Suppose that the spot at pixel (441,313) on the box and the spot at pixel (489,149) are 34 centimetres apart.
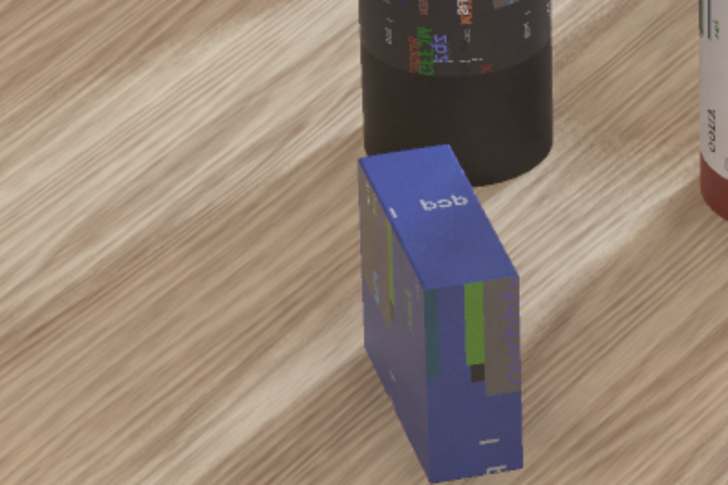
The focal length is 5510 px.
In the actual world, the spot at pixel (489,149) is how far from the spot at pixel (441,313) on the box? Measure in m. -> 0.34 m
